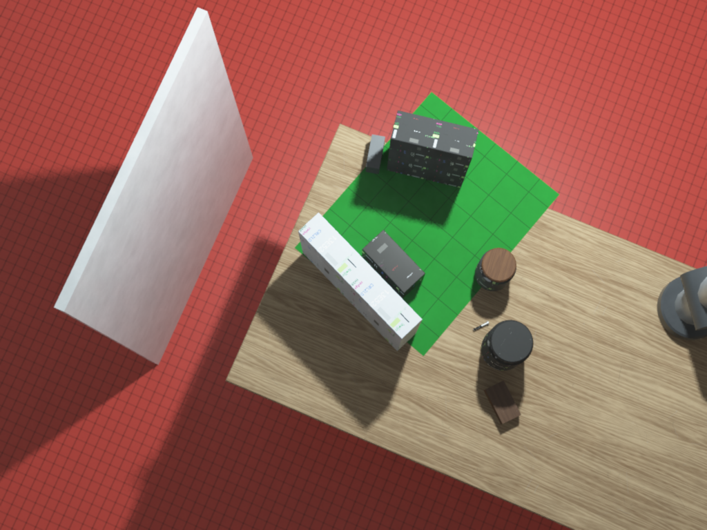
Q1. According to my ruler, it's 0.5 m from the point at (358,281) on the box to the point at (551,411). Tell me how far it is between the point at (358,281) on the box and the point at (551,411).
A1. 0.5 m

